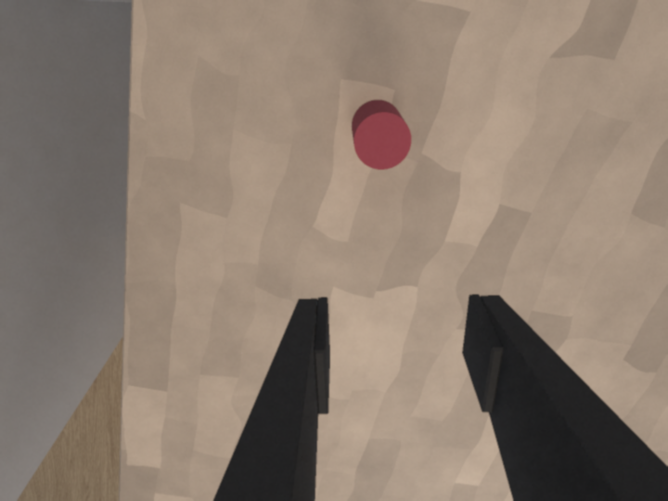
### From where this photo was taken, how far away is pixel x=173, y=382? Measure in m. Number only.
0.502

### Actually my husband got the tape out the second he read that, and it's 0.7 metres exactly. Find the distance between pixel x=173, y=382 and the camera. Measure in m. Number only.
0.7

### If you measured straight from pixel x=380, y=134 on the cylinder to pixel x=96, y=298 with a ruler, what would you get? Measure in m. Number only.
1.586

